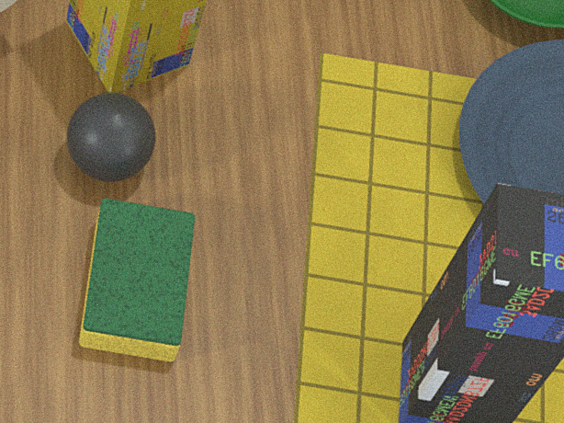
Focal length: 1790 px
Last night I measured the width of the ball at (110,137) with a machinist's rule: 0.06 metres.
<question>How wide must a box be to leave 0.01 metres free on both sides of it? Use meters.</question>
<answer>Going by the figure you gave, it's 0.08 metres.</answer>
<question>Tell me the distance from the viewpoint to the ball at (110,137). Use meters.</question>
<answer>The camera is 1.21 metres from the ball at (110,137).</answer>
